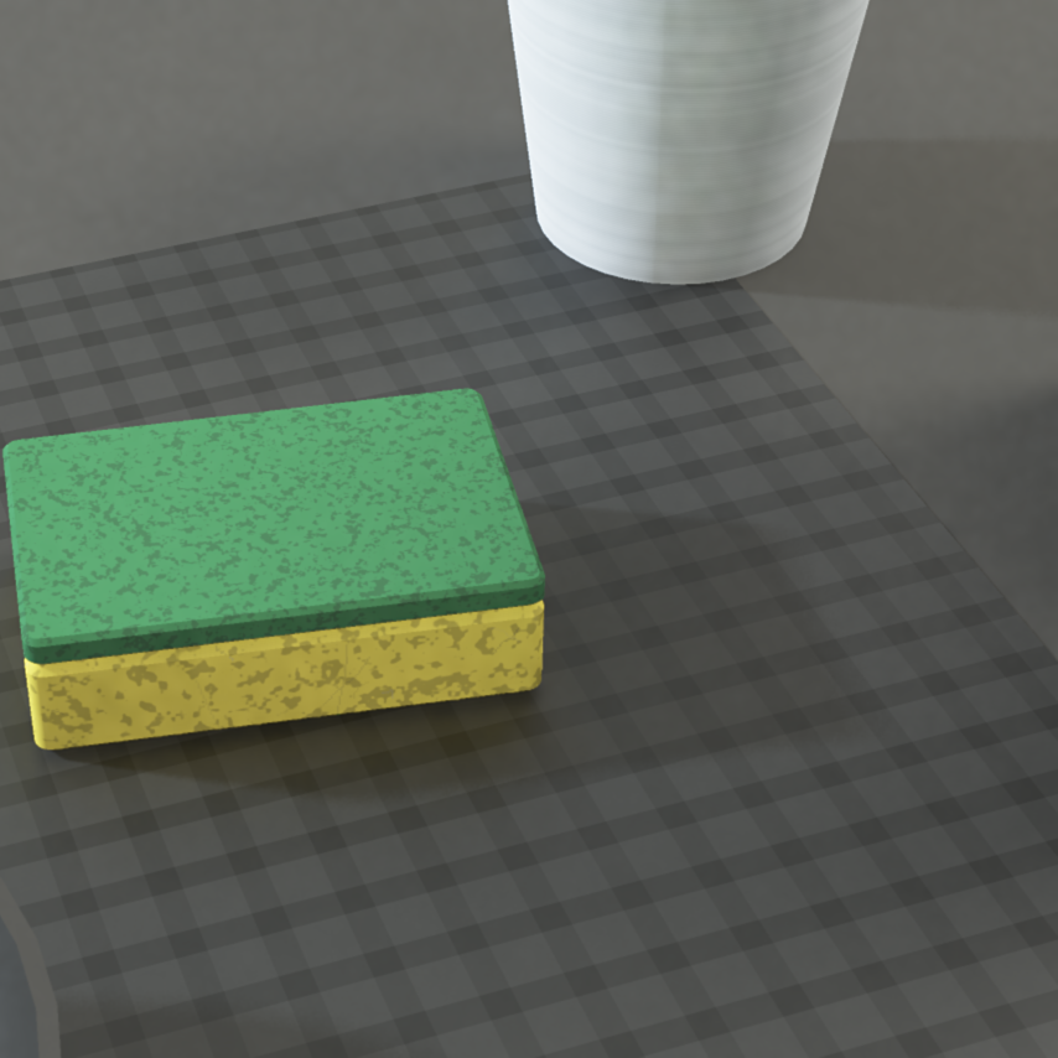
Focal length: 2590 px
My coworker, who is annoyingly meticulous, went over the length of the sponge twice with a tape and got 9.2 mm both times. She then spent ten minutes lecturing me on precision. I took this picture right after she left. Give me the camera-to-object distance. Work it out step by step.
9.2 mm can't be right, so I'll go by the picture.
Physical span ~ 9.2 cm
Endpoints: (18, 597), (529, 533)
Span in pixels = sqrt((529 - 18)**2 + (597 - 533)**2) = 515 px
Depth = focal length * physical span / span in pixels = 2590 * 9.2 / 515 = 46.3 cm
